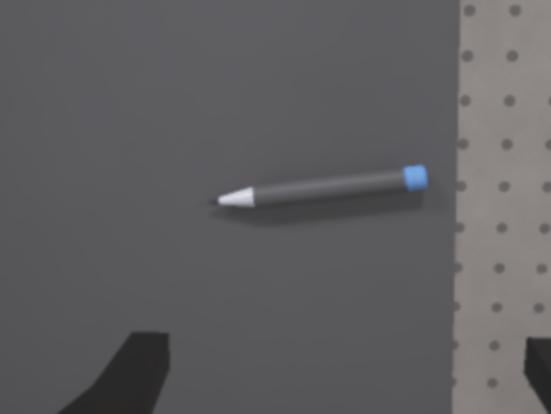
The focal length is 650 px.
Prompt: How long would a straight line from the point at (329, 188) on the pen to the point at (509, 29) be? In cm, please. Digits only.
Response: 9.8

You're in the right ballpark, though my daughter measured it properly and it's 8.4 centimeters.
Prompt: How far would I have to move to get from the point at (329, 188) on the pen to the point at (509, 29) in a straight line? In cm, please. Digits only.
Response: 8.4

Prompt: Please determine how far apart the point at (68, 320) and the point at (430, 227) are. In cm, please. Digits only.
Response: 14.5

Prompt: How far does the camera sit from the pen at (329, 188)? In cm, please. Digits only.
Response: 23.2

